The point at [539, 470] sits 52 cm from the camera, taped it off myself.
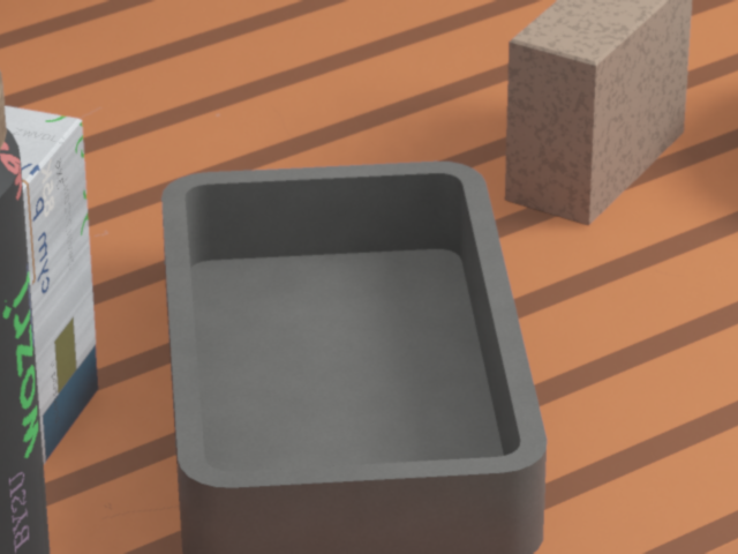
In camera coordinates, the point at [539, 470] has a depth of 52 cm.
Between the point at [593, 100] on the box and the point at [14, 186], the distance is 18.2 cm.
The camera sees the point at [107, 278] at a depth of 60.4 cm.
